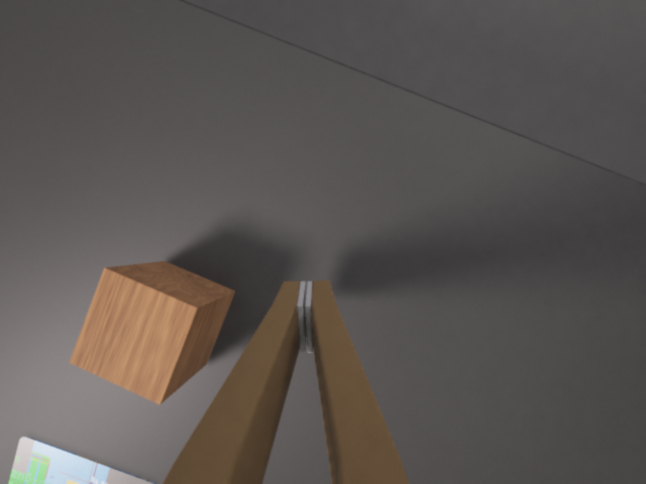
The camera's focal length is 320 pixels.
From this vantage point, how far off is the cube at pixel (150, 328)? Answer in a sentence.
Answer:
Its depth is about 0.133 metres.
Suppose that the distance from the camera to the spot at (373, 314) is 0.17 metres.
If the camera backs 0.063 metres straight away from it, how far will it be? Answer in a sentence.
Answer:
That would be 0.233 metres.
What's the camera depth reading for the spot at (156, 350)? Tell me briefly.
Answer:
0.134 metres from the camera.
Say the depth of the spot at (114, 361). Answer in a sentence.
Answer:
That's 0.136 metres.
